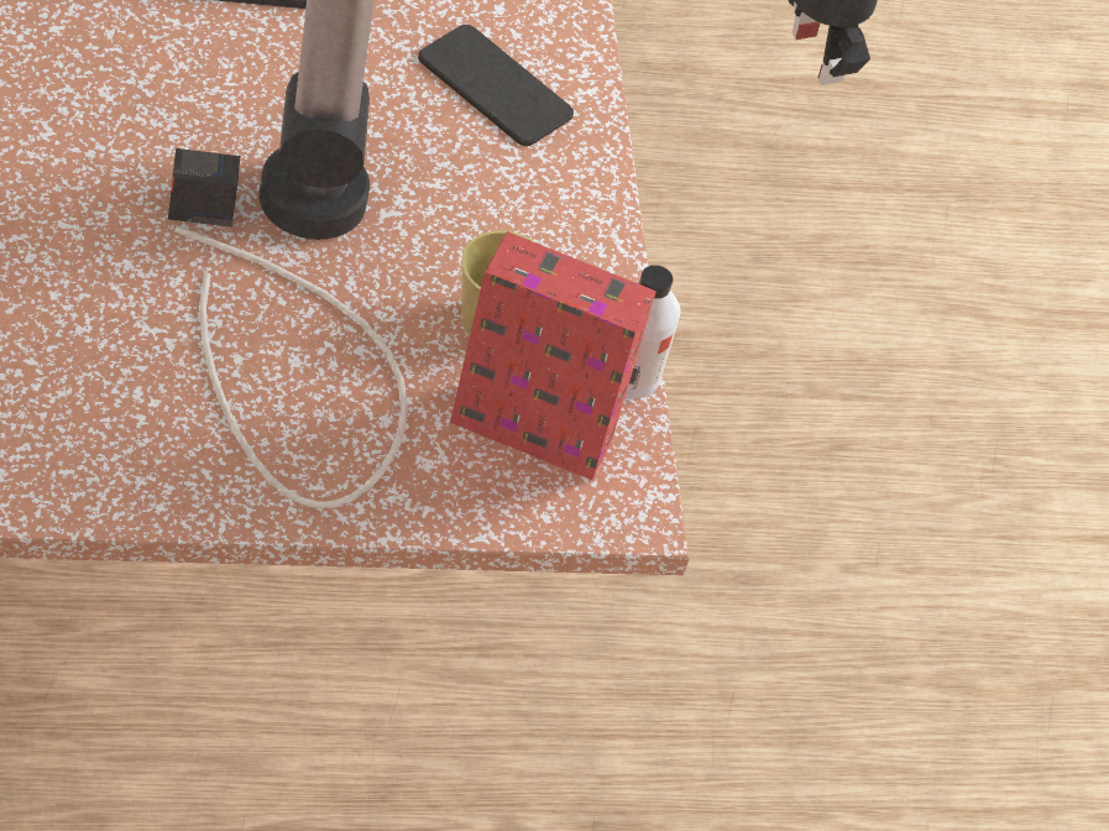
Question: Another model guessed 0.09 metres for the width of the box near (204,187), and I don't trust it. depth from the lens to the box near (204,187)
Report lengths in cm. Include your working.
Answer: True size ≈ 6.1 cm
Opposite edges: (172, 183), (236, 191)
Size in the image = √((236 − 172)² + (191 − 183)²) = 64 px
Focal length ≈ 3320 px
Depth = focal length × true size / size in the image = 3320 × 6.1 / 64 = 316.4 cm
